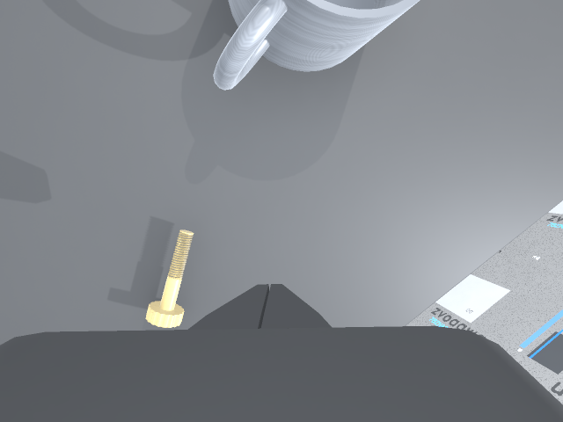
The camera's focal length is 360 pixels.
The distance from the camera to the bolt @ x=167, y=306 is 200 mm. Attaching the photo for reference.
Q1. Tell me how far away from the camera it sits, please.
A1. 200 mm.

